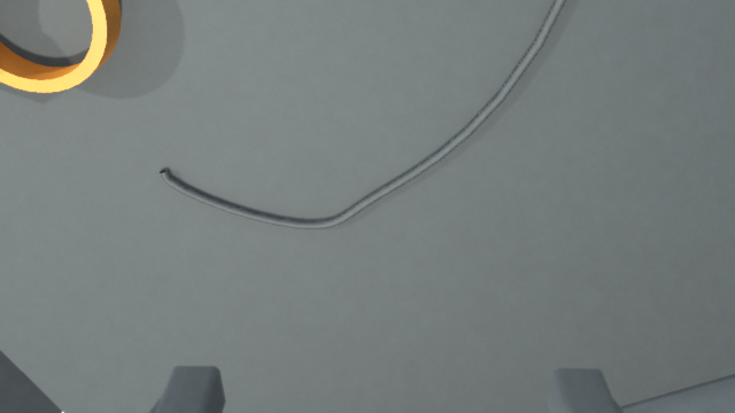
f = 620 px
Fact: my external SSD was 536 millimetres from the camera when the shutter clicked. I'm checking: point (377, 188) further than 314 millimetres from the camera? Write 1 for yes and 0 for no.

1

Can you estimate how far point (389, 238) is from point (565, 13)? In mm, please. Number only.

191

